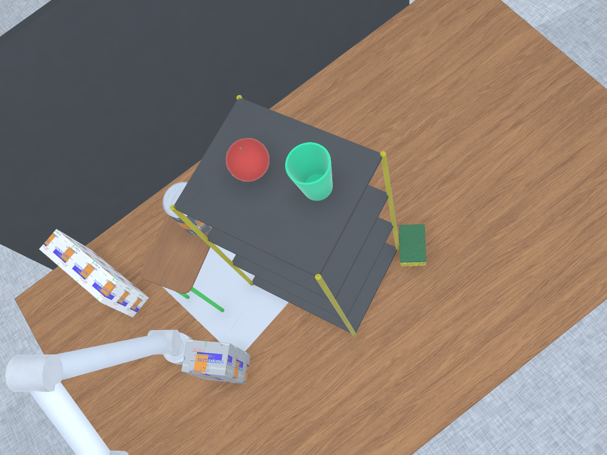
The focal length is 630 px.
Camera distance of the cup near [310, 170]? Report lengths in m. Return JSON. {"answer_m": 0.98}
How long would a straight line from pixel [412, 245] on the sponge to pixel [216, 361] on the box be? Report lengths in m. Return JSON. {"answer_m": 0.496}
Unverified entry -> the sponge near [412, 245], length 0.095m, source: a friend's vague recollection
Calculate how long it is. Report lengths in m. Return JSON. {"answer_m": 0.094}
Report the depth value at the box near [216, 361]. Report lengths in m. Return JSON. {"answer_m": 1.269}
